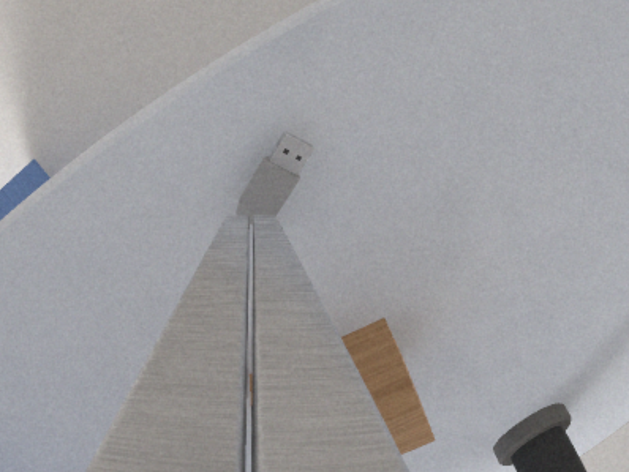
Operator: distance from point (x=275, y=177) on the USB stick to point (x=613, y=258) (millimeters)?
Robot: Roughly 248 millimeters.
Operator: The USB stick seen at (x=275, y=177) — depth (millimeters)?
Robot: Roughly 140 millimeters.
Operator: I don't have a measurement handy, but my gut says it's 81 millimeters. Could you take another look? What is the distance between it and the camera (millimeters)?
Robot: Roughly 140 millimeters.
